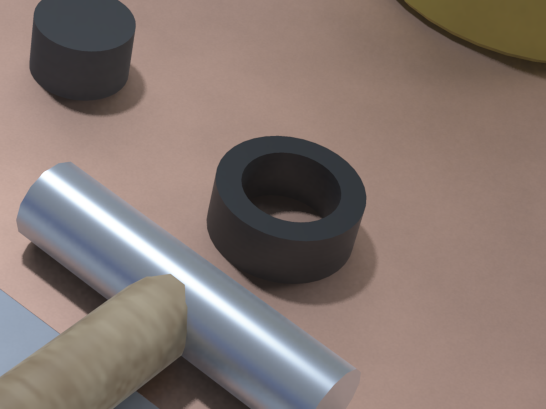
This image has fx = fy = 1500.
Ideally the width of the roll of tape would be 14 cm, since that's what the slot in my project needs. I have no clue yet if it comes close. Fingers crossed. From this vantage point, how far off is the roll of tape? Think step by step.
Physical span ≈ 4.7 cm
Edges: (213, 187), (357, 232)
Apparent span = √((357 - 213)² + (232 - 187)²) = 151 px
Depth = focal length × physical span / apparent span = 1500 × 4.7 / 151 = 46.7 cm
